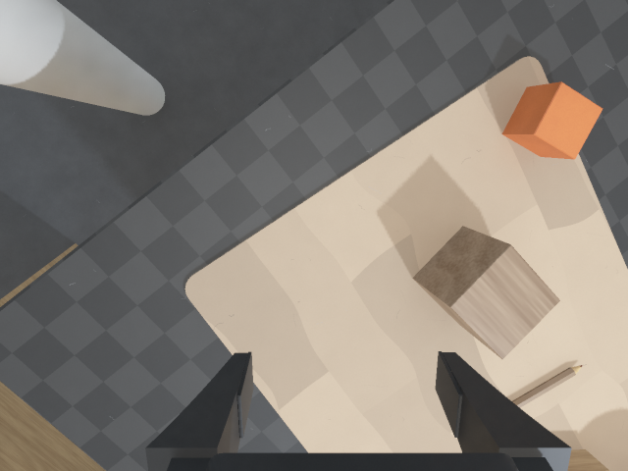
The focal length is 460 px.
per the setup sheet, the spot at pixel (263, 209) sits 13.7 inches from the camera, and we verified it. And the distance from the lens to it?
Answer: 13.7 inches
